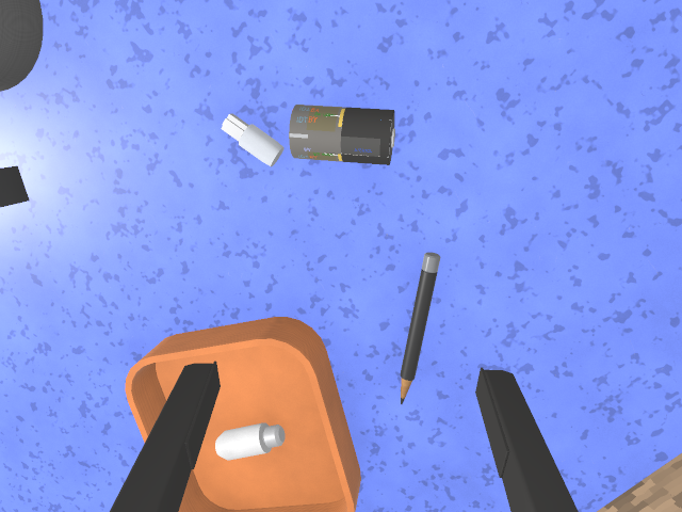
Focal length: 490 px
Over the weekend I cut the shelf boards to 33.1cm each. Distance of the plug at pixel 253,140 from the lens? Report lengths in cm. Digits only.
31.7
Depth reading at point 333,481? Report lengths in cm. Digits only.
39.7
